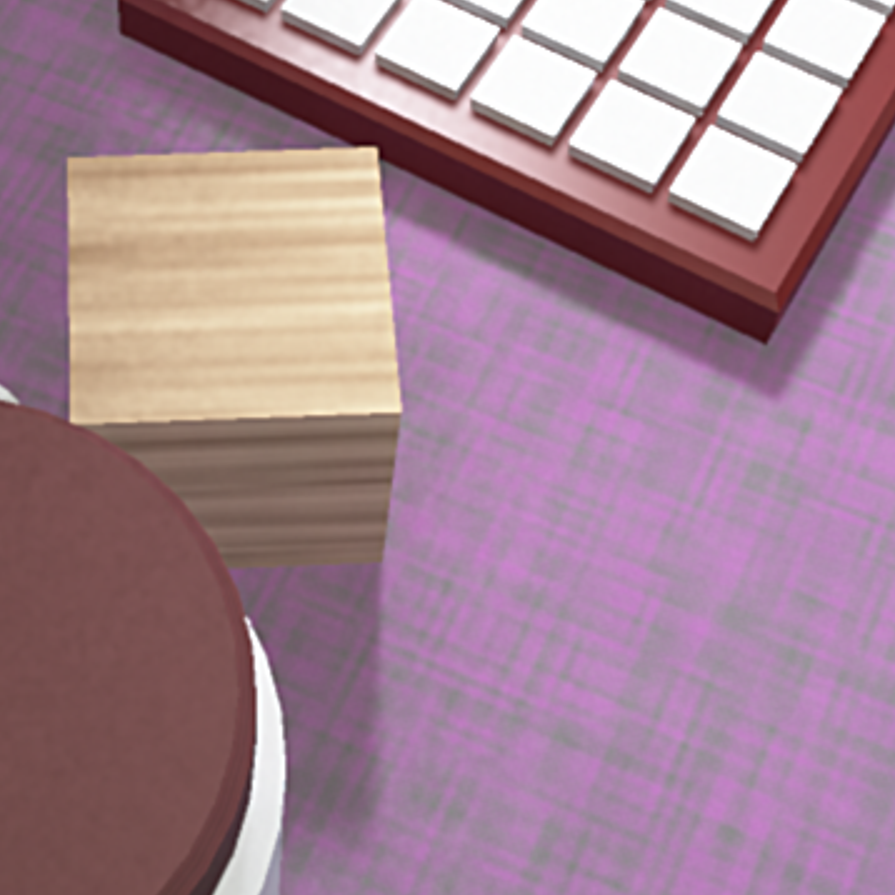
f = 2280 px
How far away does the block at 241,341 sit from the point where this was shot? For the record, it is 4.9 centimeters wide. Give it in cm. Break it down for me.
True size = 4.9 cm (given)
Opposite edges: (71, 365), (396, 355)
Size in pixels = √((396 − 71)² + (365 − 355)²) = 325 px
Depth = focal length × true size / size in pixels = 2280 × 4.9 / 325 = 34.4 cm
